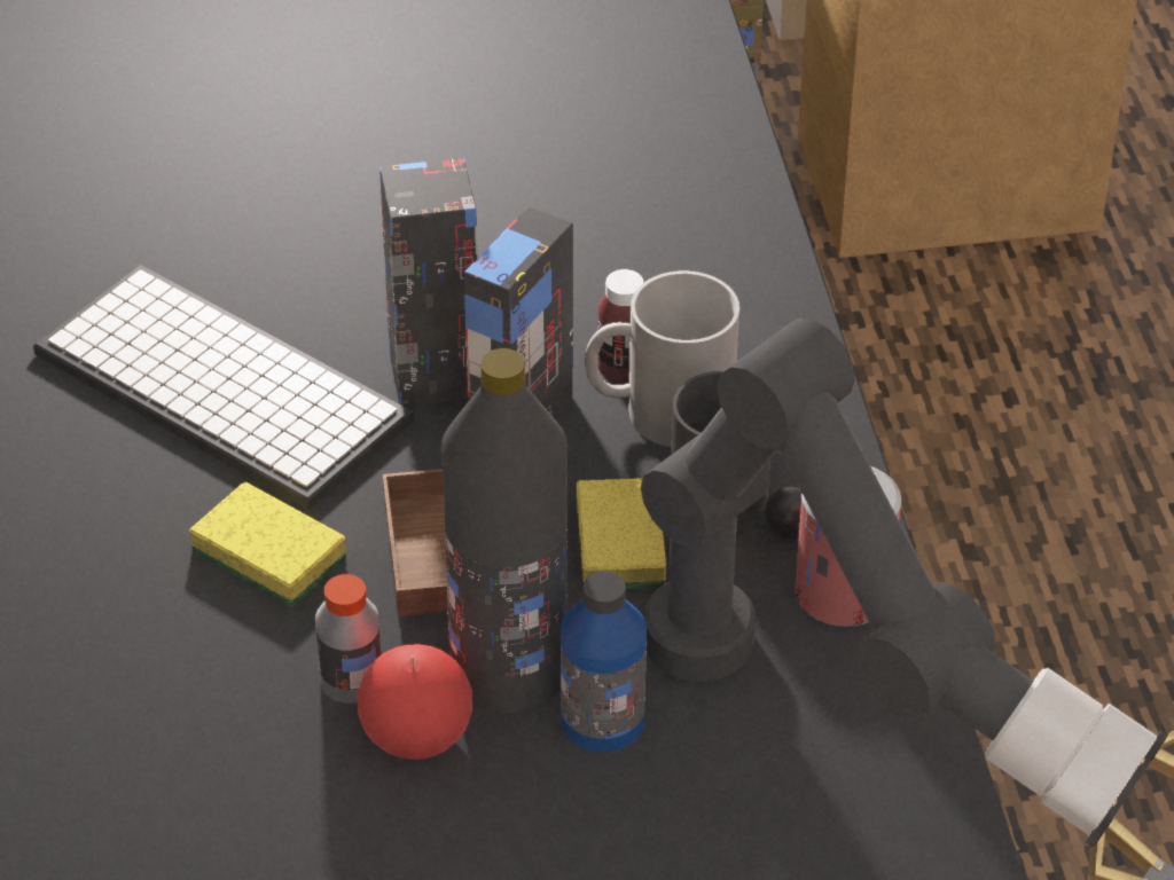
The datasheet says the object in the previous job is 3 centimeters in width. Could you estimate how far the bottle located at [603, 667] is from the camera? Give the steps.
True size ~ 6.0 cm
Endpoints: (561, 661), (644, 661)
Apparent size = 644 - 561 = 83 px
Focal length ~ 3100 px
Depth = focal length * true size / apparent size = 3100 * 6.0 / 83 = 224.1 cm
